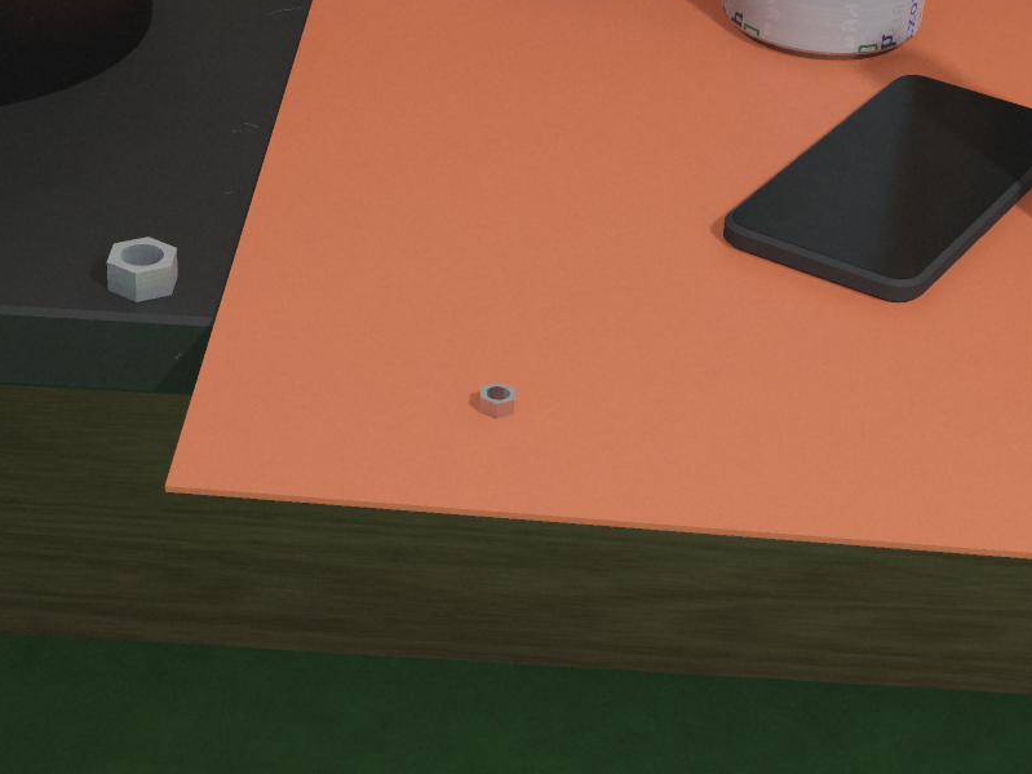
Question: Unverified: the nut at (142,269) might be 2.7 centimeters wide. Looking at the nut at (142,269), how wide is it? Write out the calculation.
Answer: Distance from the camera ≈ 72.2 cm
Endpoints: (108, 271), (176, 267)
Span in the image = √((176 − 108)² + (271 − 267)²) = 68 px
Focal length ≈ 2420 px
Real span = distance from the camera × span in the image / focal length = 72.2 × 68 / 2420 = 2.0 cm
